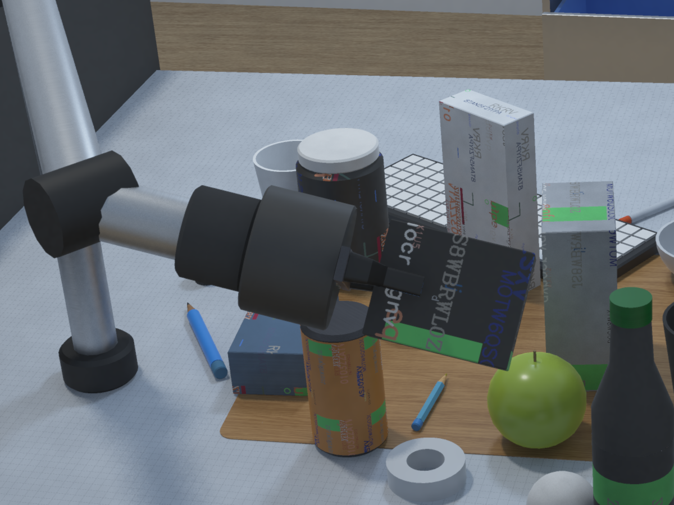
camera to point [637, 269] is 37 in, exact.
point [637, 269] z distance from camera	37 in
